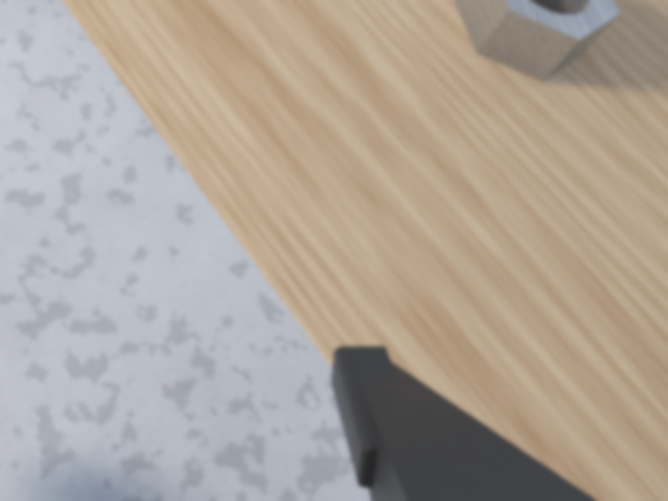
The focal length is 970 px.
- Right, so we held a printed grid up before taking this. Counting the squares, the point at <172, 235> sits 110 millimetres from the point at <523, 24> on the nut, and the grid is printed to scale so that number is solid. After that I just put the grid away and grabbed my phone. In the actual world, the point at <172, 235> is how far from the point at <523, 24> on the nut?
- 110 millimetres
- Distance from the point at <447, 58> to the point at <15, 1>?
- 113 millimetres
